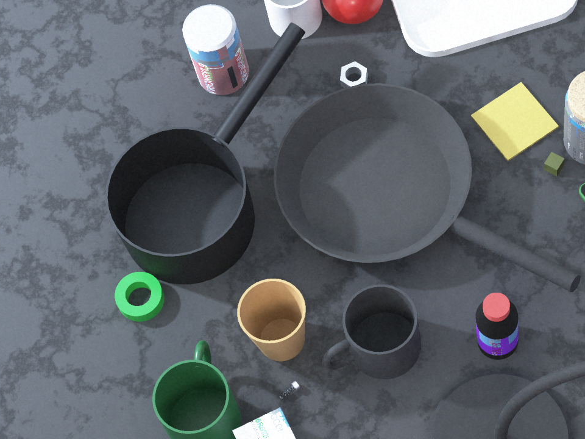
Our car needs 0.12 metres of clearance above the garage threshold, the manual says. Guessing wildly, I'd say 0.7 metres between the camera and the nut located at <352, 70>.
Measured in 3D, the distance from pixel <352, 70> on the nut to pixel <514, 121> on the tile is 0.2 metres.
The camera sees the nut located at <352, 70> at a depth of 2.3 metres.
